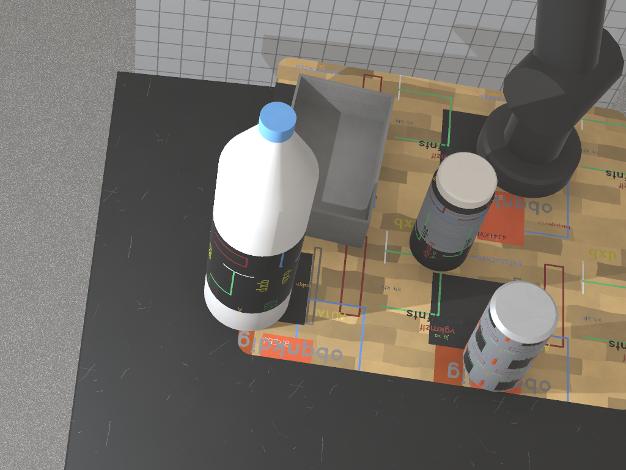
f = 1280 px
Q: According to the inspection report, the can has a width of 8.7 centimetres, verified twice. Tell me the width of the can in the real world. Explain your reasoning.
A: Actual size ≈ 8.7 cm (your figure)
Answer: 8.7 cm
